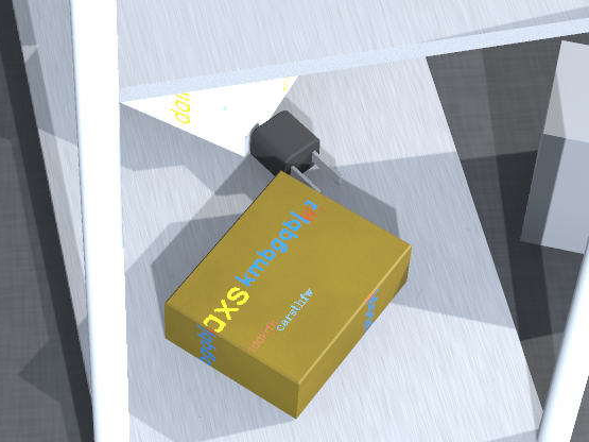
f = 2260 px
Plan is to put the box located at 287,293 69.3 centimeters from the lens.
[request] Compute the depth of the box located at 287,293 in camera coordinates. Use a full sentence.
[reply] Along the camera's viewing axis, the box located at 287,293 is 93.3 centimeters out.
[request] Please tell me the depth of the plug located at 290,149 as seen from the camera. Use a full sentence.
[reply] Along the camera's viewing axis, the plug located at 290,149 is 98.8 centimeters out.
